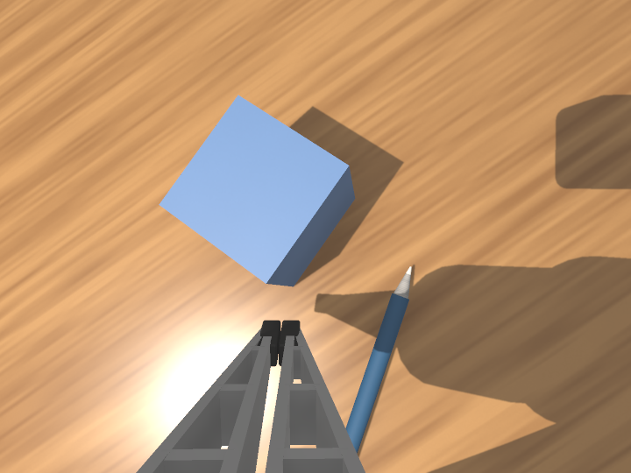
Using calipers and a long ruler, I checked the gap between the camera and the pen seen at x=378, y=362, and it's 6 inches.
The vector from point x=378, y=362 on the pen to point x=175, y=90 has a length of 6 inches.
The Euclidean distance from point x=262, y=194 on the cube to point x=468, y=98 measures 4 inches.
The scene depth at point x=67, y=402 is 7 inches.
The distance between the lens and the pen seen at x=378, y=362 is 6 inches.
